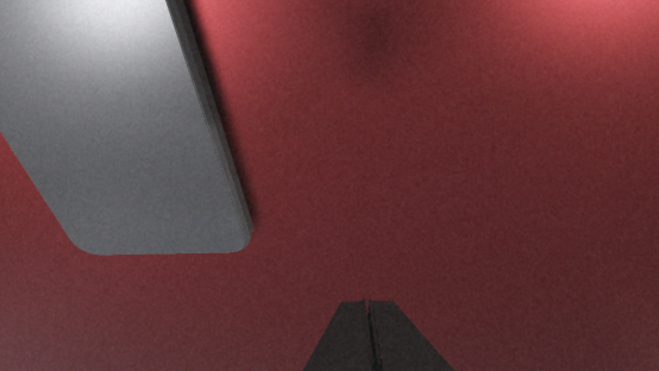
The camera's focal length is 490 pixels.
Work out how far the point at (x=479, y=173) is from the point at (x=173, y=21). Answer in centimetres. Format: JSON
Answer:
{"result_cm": 10.7}
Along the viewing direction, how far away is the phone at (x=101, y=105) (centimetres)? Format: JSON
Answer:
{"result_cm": 15.2}
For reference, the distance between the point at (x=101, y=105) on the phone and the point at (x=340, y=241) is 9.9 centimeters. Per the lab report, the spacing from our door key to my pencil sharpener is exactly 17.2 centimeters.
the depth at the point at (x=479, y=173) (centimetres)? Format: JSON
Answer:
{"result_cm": 16.6}
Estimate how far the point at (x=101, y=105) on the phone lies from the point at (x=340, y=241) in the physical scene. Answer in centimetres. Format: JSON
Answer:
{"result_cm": 9.9}
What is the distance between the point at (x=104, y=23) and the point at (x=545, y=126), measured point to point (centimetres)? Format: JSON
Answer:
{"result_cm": 13.4}
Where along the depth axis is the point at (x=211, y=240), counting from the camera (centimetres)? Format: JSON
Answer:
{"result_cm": 18.8}
